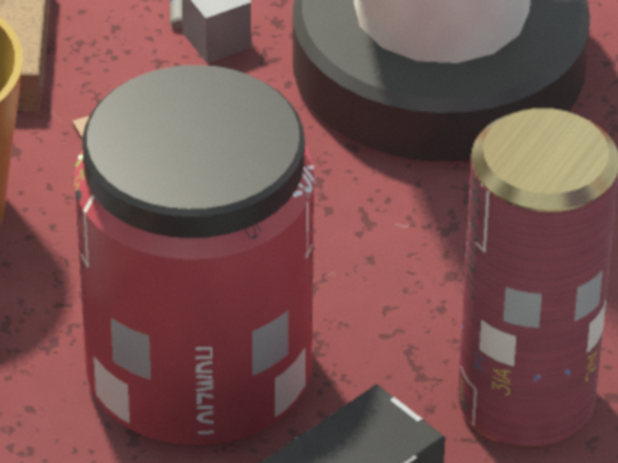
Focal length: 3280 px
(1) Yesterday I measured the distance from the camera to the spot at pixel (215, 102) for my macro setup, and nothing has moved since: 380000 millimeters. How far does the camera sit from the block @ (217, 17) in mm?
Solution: around 1406 millimeters
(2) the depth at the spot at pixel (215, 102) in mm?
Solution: I think there's been a mix-up: it looks like 1214 millimeters, not 380000 millimeters.
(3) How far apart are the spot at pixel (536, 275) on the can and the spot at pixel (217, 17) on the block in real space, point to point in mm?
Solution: around 269 millimeters
